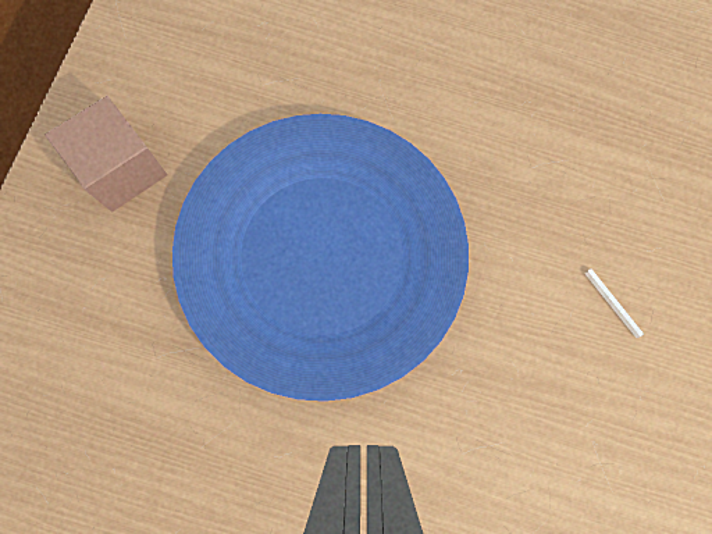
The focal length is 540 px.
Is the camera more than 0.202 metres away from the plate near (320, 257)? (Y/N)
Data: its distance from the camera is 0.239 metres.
Y
